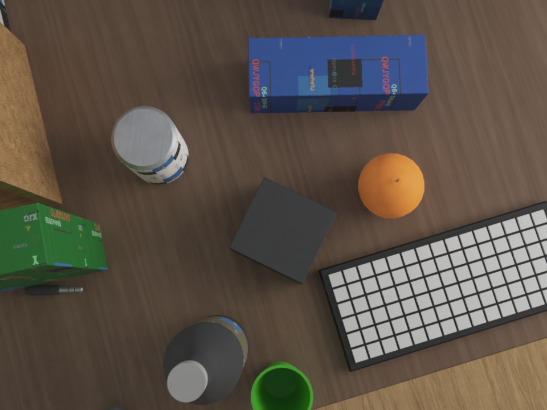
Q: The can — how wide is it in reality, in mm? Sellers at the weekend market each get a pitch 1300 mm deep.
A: 70 mm.
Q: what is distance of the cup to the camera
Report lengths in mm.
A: 788 mm.
